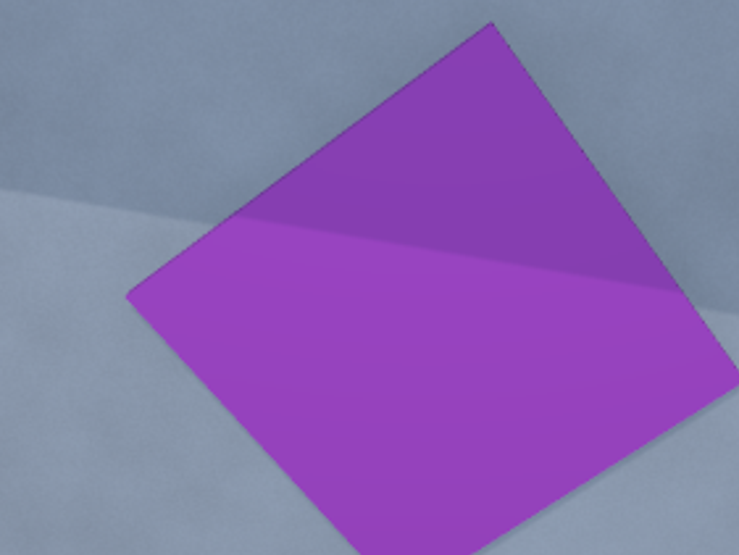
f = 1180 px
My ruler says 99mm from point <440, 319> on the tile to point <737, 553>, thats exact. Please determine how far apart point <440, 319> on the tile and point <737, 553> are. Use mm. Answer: 99mm
